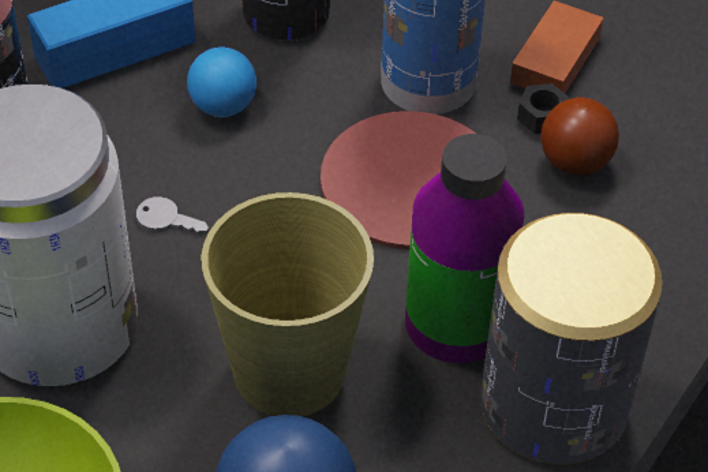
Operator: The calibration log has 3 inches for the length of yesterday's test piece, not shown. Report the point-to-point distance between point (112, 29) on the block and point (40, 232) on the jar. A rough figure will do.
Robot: Straight line: 10 inches.
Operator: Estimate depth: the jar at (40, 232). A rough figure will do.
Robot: I'd say 30 inches.
